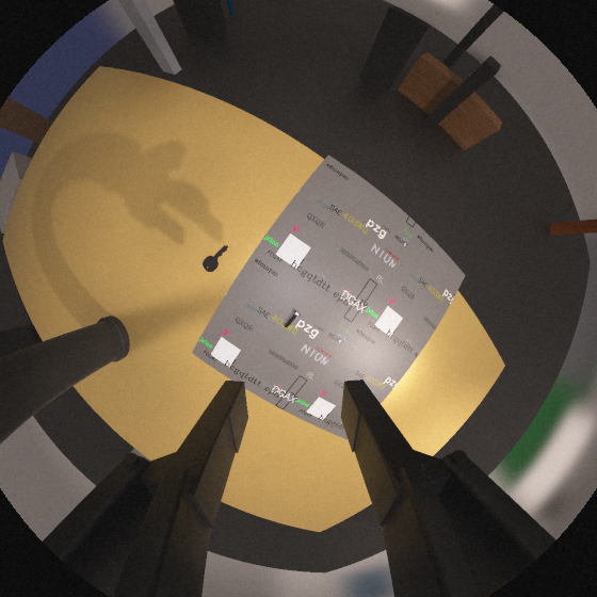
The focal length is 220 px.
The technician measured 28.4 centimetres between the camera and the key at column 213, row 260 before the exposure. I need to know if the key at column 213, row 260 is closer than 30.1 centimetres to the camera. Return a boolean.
true
